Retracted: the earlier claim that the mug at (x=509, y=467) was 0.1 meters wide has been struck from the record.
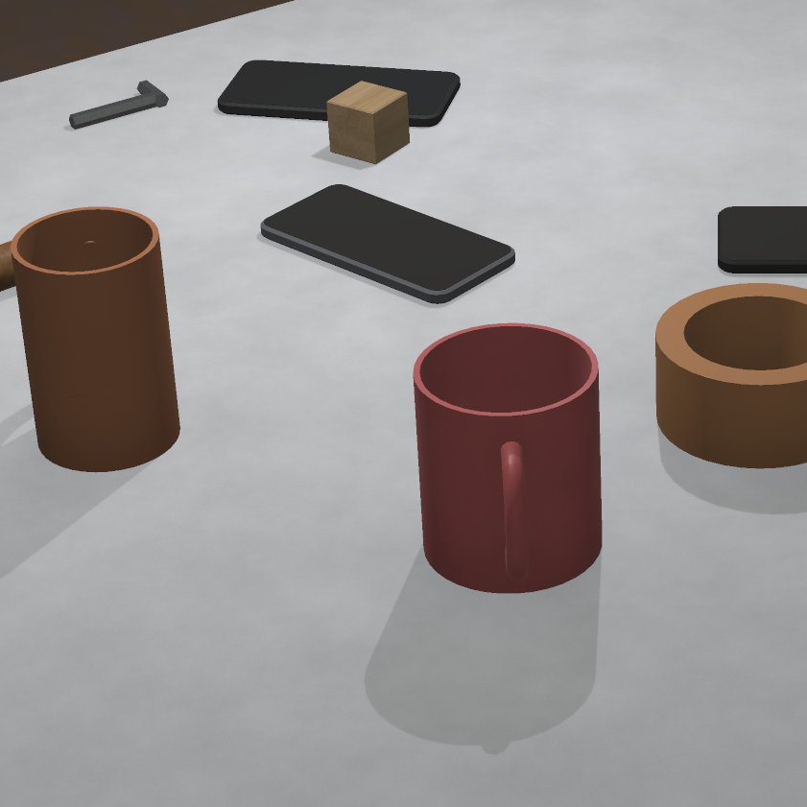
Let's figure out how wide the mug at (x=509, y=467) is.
Just about 0.08 meters.
